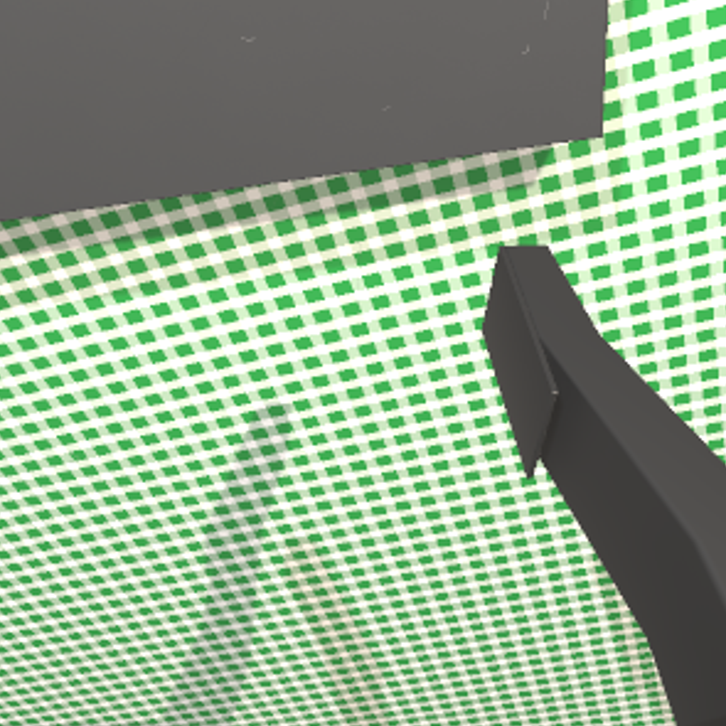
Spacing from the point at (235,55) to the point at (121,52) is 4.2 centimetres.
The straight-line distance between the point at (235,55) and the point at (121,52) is 4.2 centimetres.
